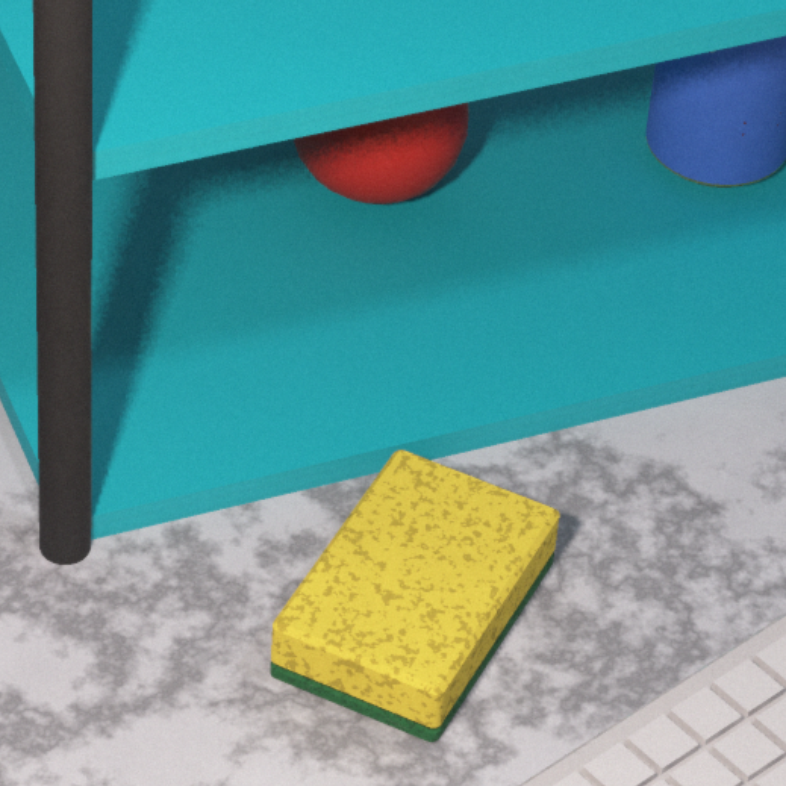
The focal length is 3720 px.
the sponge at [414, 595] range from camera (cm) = 119.5
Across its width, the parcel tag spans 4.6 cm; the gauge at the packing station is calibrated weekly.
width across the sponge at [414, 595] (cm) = 6.4
